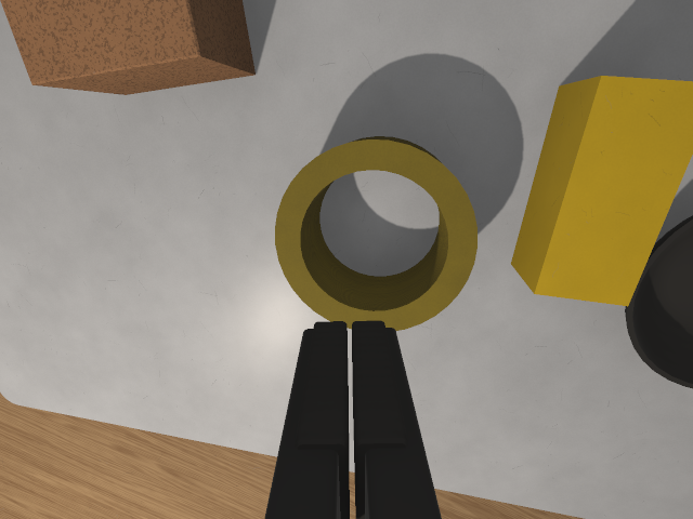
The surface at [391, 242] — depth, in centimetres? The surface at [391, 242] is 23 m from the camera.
23 m can't be right. It looks like about 22.8 centimeters.

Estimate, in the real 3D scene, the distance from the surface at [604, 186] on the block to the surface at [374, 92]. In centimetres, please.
roughly 12.5 centimeters

